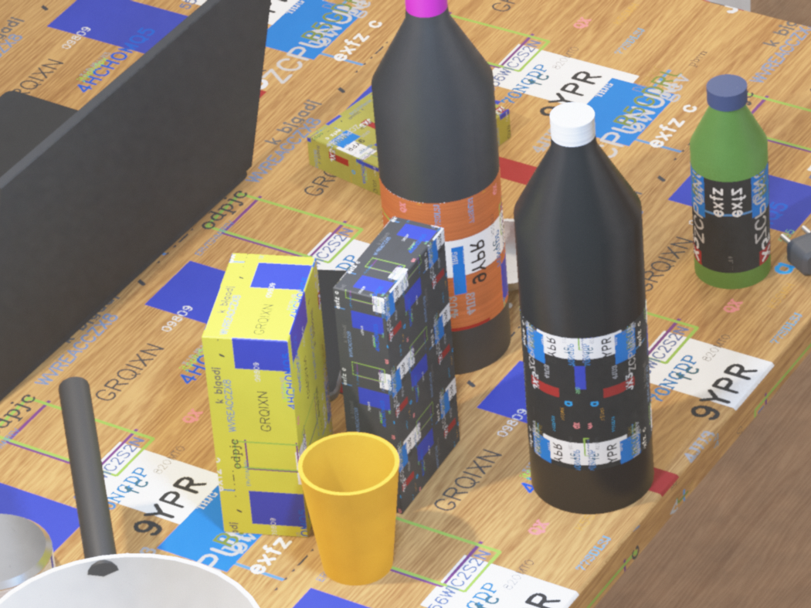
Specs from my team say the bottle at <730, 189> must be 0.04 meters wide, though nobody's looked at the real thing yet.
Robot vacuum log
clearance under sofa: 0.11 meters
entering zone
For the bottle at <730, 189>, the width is 0.06 meters.
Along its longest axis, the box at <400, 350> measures 0.21 meters.
